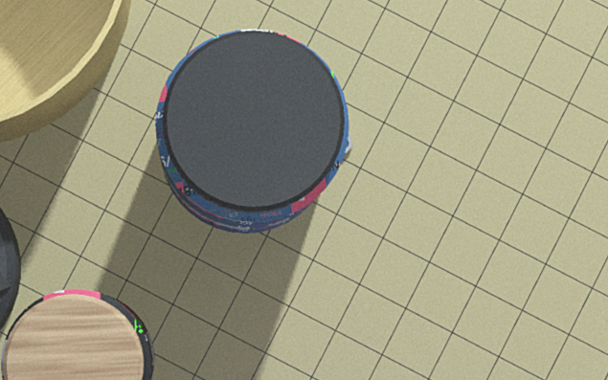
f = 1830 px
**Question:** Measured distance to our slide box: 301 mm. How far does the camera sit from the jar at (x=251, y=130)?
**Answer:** 786 mm.

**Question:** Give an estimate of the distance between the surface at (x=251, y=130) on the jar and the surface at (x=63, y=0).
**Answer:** 175 mm.

